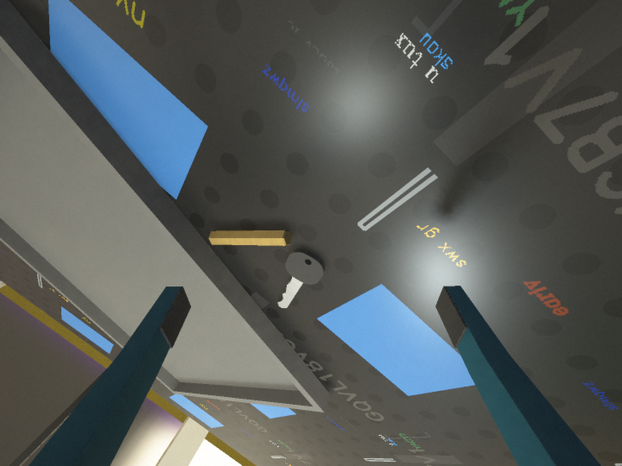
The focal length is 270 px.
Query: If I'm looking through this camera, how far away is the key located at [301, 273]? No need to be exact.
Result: ~15cm
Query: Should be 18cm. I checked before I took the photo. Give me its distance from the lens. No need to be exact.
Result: 18cm
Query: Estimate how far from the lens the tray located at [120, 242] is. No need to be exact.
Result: ~25cm
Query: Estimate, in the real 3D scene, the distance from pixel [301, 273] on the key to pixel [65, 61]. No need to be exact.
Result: ~19cm
